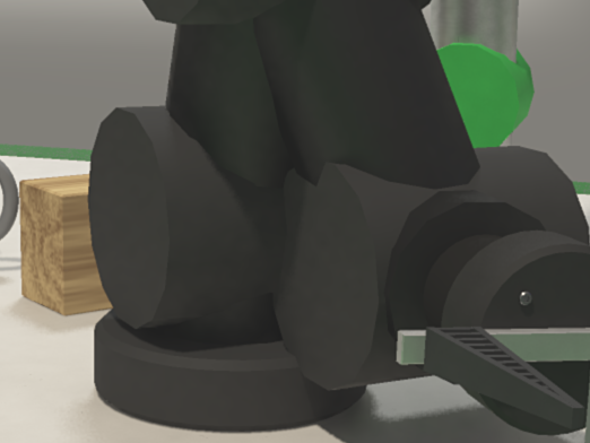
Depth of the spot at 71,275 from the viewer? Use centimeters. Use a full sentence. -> Along the camera's viewing axis, the spot at 71,275 is 89.2 centimeters out.
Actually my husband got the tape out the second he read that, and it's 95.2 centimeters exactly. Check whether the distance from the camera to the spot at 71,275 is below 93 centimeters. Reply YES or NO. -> NO
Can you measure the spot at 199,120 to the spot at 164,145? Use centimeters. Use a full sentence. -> Measured point to point, the spot at 199,120 and the spot at 164,145 are 2.1 centimeters apart.
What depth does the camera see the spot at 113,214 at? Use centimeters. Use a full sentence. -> The spot at 113,214 is at a depth of 79.3 centimeters.
